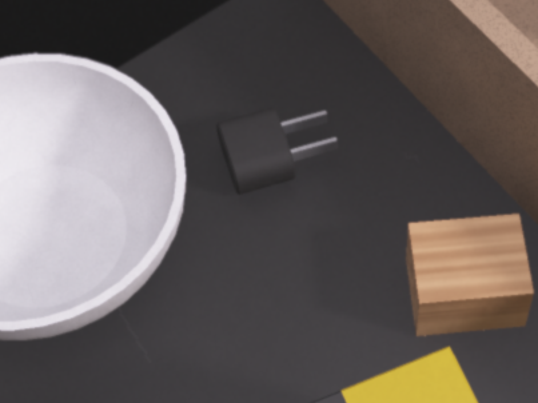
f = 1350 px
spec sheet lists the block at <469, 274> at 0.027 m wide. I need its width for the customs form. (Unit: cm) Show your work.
Physical size = 2.7 cm, as given
There's nothing to calculate: the width is 2.7 cm.
